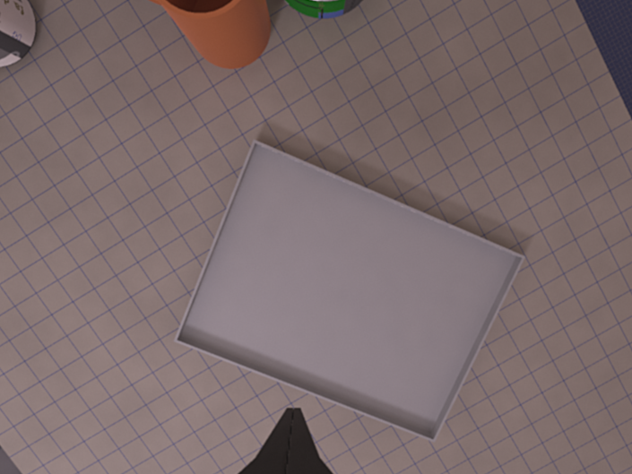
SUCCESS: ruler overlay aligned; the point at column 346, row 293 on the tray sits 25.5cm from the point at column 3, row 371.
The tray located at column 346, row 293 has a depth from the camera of 25.6cm.
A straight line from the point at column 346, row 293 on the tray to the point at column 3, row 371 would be 25.5cm long.
